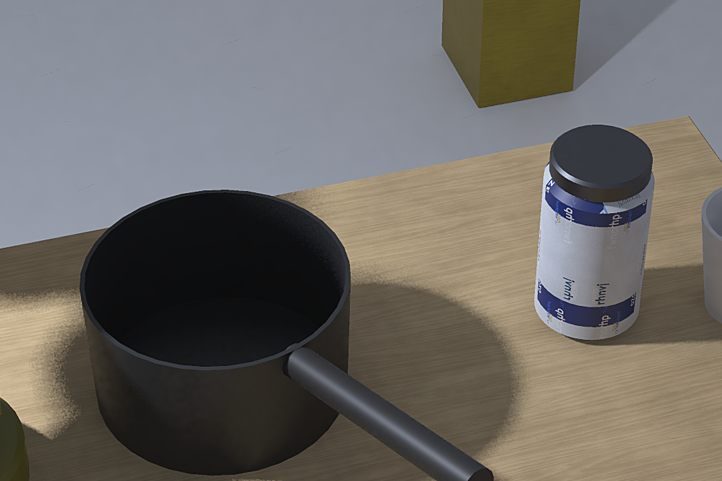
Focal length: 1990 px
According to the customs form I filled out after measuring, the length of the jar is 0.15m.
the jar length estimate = 0.15m.
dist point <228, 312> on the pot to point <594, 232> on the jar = 0.27m.
